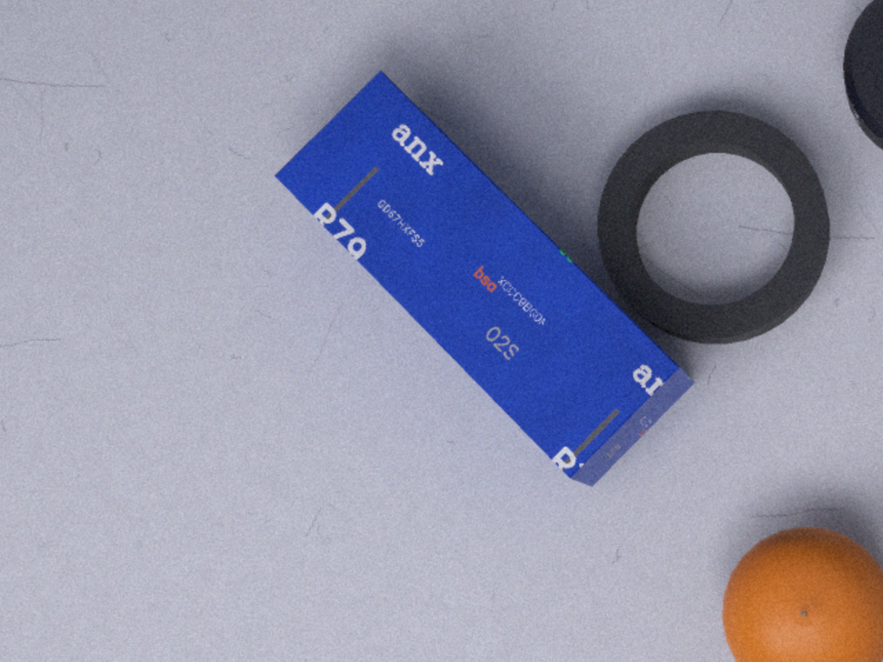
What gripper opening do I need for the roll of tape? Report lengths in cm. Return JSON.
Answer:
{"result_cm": 10.7}
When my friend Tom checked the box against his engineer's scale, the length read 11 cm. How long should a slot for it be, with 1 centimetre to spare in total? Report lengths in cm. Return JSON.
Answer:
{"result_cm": 12}
